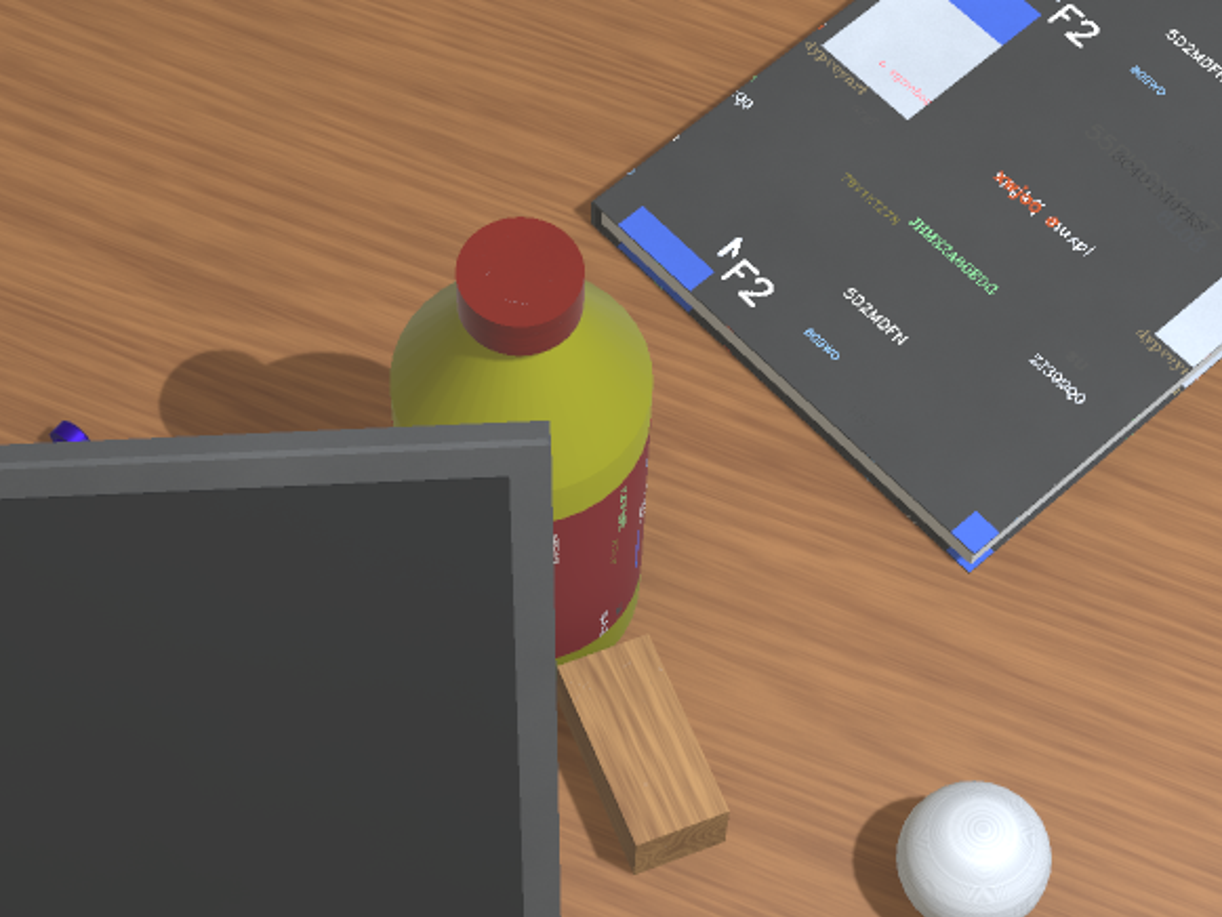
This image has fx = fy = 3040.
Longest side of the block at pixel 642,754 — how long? The longest visible dimension of the block at pixel 642,754 is 2.3 inches.
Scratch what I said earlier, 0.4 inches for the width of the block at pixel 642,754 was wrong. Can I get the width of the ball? For the ball, the width is 1.5 inches.
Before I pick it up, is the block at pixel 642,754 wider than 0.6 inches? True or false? true
